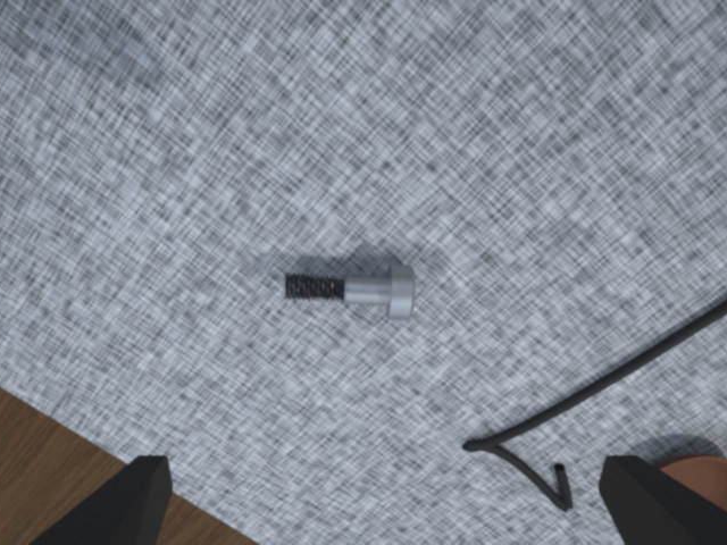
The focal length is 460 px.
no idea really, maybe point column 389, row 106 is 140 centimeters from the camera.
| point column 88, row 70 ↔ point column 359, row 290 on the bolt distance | 17.3 centimeters |
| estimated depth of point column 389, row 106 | 23 centimeters |
